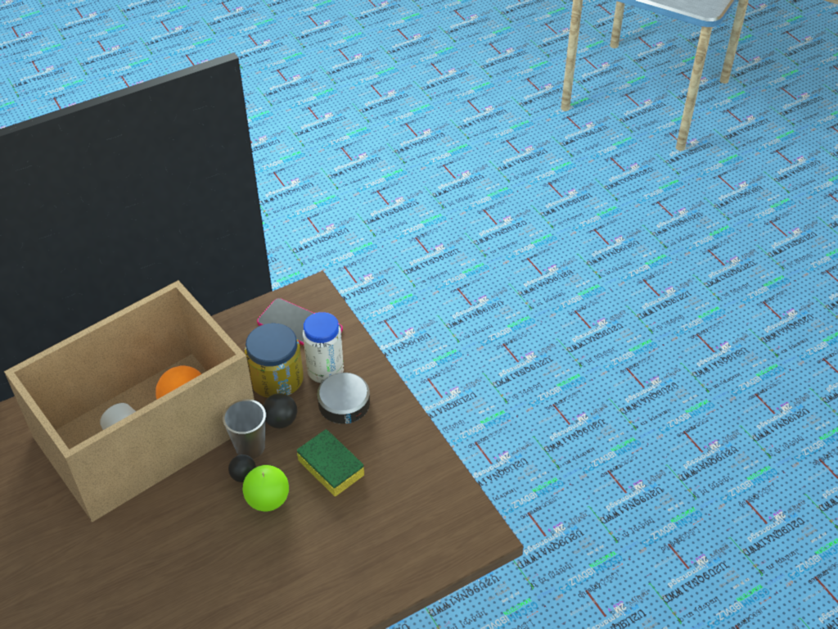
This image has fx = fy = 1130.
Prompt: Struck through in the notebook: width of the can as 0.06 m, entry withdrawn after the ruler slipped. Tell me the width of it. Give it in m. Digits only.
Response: 0.08

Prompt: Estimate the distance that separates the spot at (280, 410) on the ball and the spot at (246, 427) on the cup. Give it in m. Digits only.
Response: 0.06

